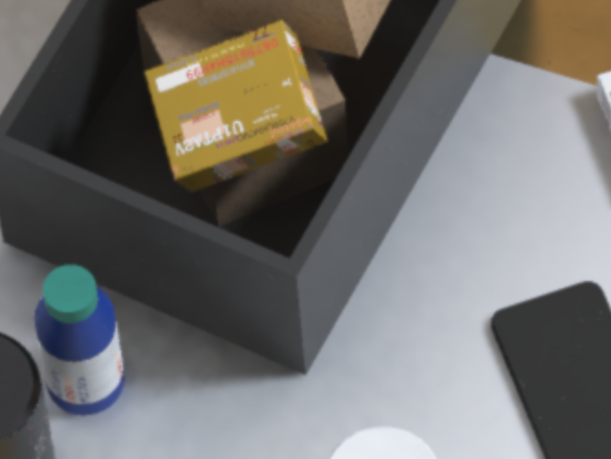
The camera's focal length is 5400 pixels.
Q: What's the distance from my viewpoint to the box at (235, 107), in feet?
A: ~10.1 ft
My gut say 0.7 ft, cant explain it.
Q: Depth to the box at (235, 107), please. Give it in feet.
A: ~10.1 ft
